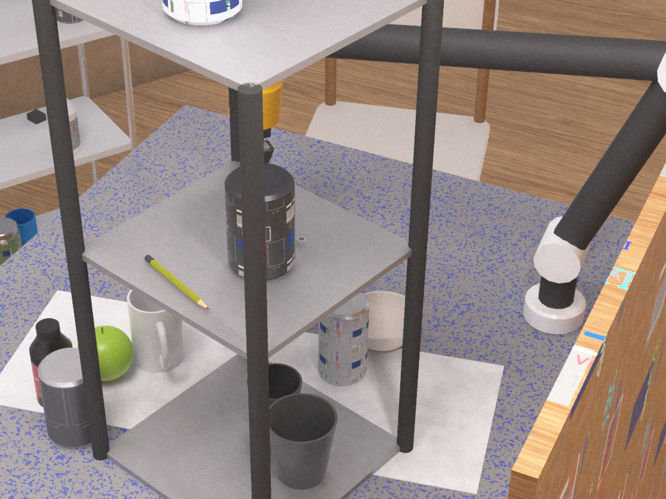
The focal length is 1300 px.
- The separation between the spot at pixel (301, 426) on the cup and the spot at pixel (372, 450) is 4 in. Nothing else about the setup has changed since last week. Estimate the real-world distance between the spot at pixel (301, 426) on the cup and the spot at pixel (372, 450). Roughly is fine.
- It comes to 4 in.
